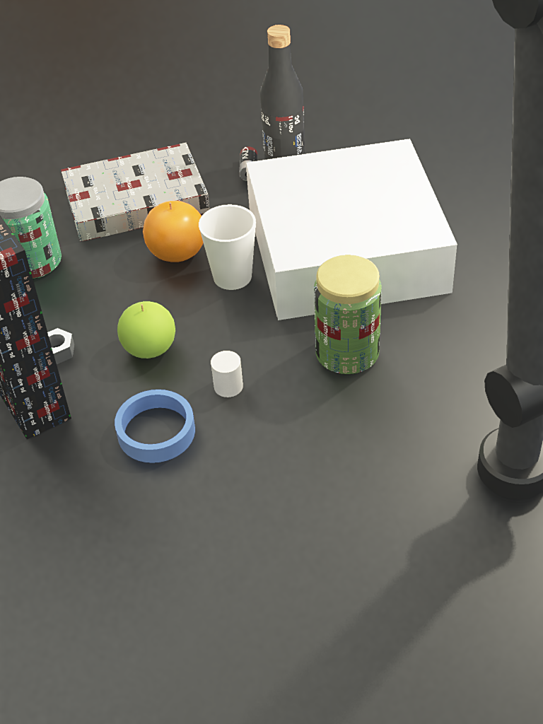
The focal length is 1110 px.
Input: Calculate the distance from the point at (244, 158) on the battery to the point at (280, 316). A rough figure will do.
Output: 0.32 m
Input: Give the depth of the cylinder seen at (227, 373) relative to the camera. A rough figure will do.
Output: 1.31 m
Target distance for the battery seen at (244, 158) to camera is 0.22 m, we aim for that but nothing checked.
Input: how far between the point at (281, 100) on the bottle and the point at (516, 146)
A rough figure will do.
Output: 0.62 m
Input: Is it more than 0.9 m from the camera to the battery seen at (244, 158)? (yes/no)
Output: yes
